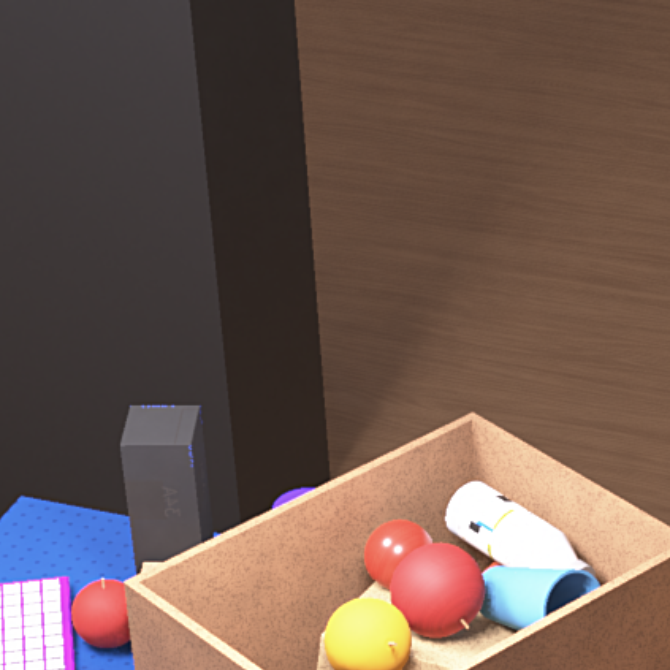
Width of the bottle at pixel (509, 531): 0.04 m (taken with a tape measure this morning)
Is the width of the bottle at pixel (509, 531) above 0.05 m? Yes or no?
no
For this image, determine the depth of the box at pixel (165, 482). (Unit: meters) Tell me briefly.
Seen from the camera, the box at pixel (165, 482) lies at a depth of 2.01 m.
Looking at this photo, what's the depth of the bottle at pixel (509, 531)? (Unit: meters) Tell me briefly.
The distance from the camera to the bottle at pixel (509, 531) is 1.93 m.
